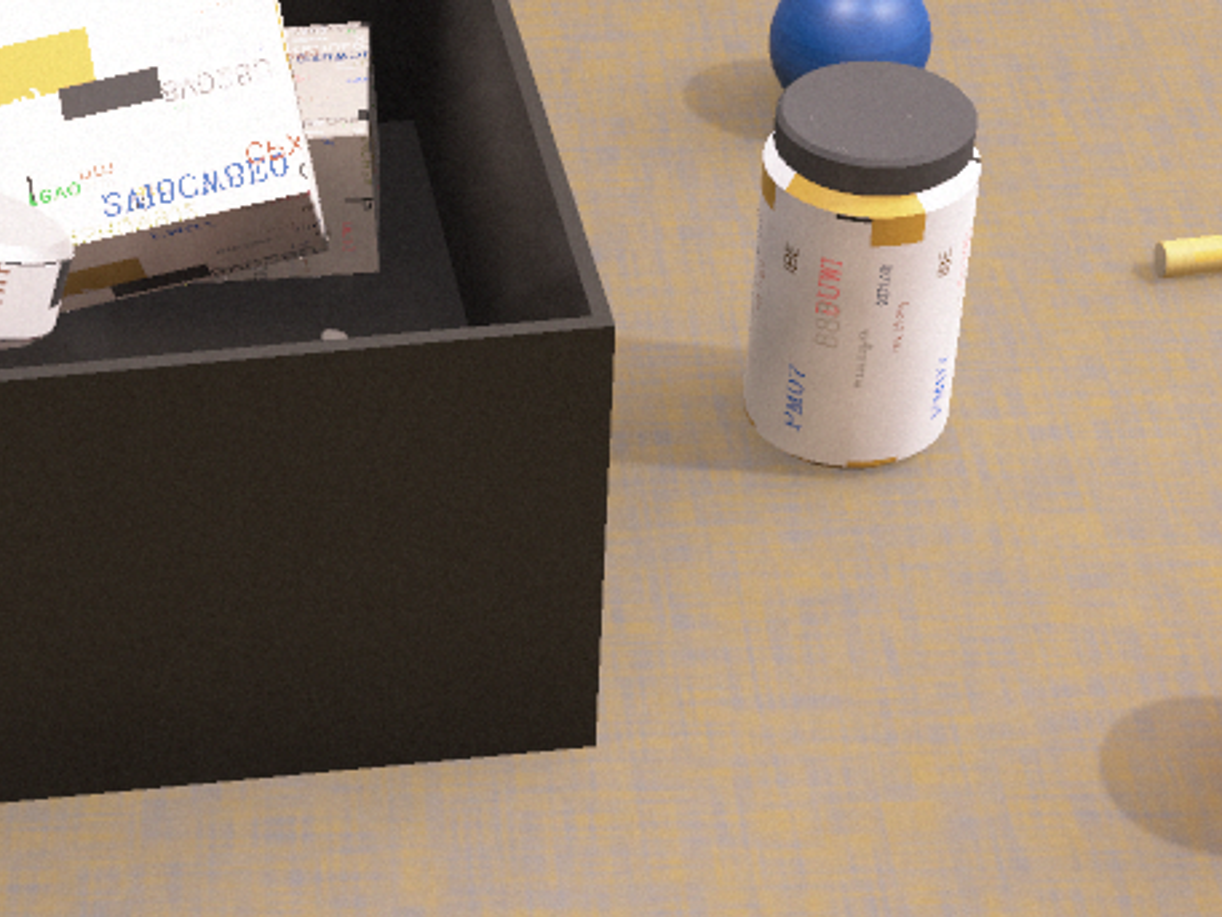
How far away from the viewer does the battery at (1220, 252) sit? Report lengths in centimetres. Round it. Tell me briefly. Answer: Maybe 123 cm.
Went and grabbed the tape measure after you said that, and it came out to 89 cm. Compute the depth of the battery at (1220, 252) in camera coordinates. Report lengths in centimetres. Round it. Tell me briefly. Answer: The stated value is 89 cm.
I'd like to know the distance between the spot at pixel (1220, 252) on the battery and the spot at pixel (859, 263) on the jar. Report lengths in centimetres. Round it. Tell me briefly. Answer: I get 16 cm.
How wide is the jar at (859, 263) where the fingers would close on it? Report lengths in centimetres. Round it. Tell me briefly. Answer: 5 cm wide.
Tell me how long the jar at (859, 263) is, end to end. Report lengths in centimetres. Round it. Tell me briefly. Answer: 10 cm end to end.
